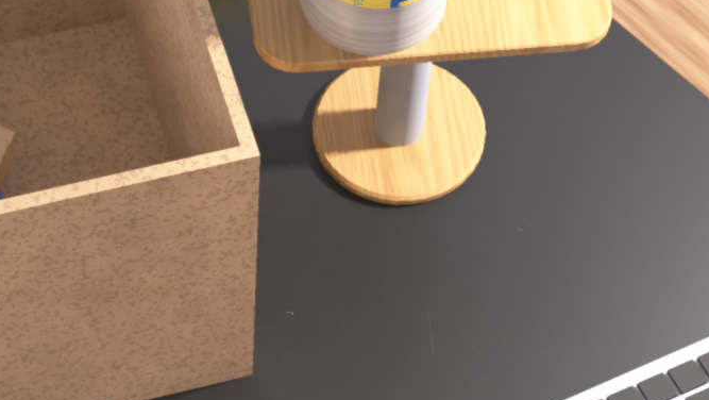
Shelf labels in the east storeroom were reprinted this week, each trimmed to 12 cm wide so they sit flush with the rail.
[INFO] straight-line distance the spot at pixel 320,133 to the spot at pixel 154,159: 10 cm.
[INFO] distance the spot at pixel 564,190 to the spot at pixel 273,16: 25 cm.
